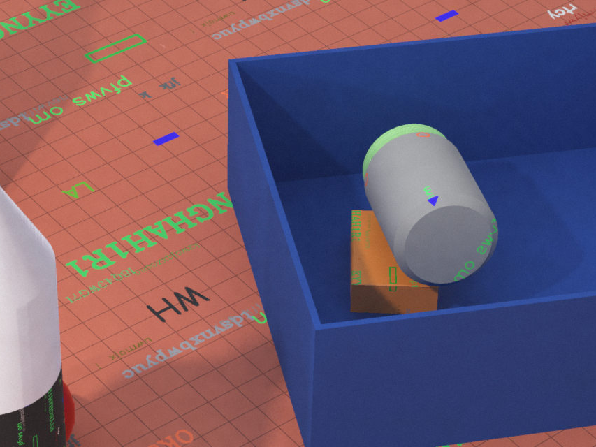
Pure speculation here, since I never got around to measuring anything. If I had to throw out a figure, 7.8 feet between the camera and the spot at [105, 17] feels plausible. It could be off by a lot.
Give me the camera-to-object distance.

approx. 6.1 feet

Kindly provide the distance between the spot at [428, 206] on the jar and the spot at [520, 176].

approx. 0.7 feet

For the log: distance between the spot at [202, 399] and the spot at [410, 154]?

approx. 0.7 feet

